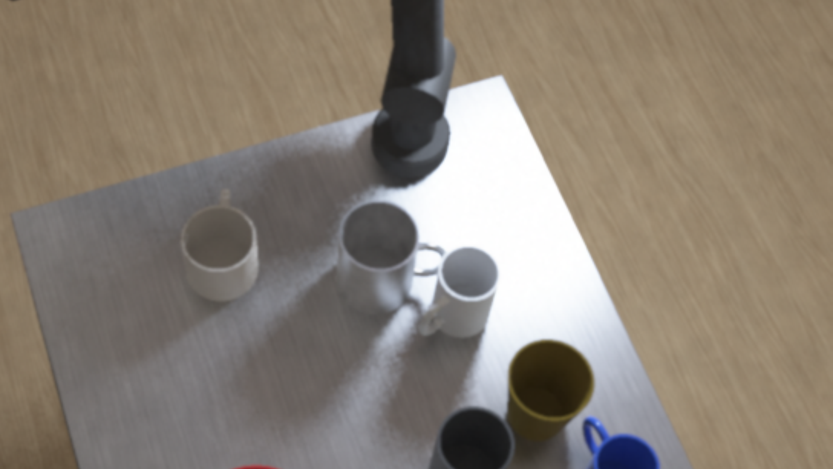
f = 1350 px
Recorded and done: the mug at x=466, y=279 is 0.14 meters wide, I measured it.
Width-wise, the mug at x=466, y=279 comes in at 0.14 meters.
